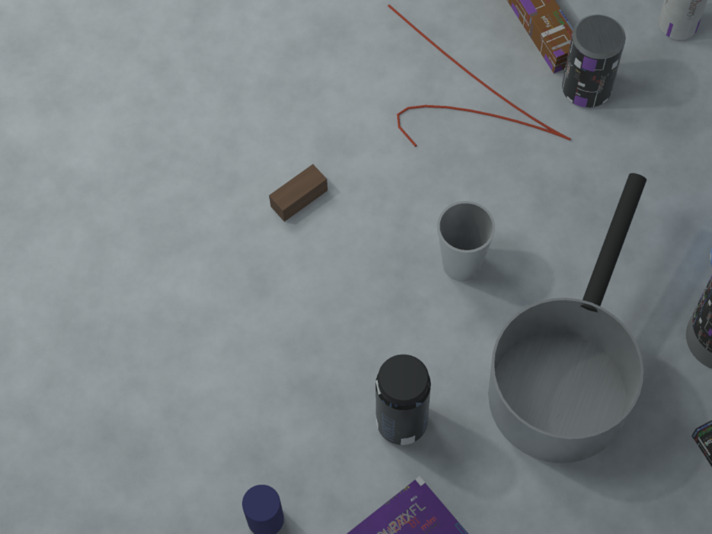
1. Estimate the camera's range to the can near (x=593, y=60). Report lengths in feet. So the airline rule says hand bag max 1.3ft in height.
5.7ft
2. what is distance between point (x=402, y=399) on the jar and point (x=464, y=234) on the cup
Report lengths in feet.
0.9ft
